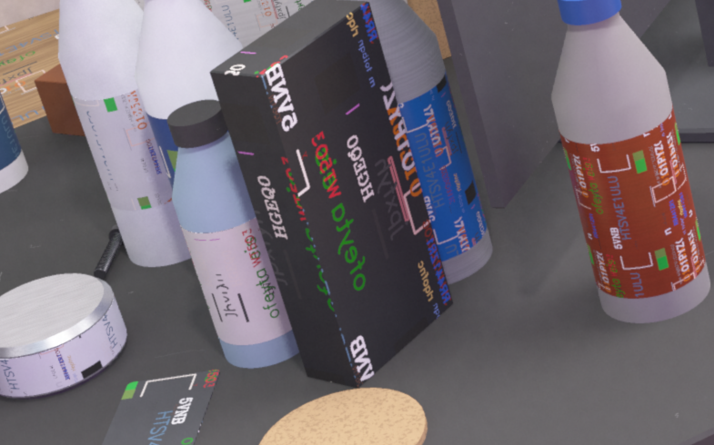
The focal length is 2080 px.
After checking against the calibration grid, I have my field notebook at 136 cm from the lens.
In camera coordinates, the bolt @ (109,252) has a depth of 128 cm.
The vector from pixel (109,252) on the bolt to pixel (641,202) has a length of 39 cm.
